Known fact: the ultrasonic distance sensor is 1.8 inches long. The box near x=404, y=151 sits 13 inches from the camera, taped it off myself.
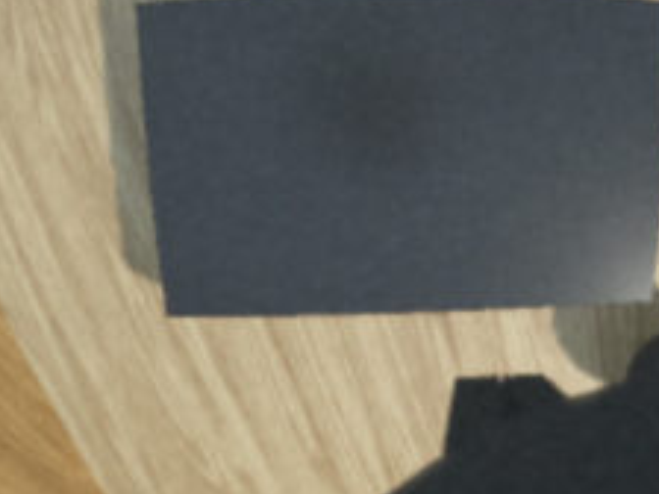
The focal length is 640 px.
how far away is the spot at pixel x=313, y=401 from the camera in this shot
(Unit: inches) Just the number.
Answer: 16.4
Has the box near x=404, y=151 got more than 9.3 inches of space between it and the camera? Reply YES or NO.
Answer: YES
